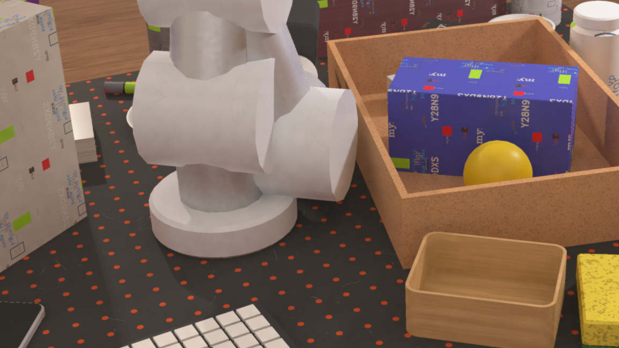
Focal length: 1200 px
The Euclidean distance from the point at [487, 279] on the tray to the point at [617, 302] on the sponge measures 13 cm.
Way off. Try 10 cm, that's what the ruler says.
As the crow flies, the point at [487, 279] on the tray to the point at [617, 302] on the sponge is 10 cm.
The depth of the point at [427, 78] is 95.6 cm.
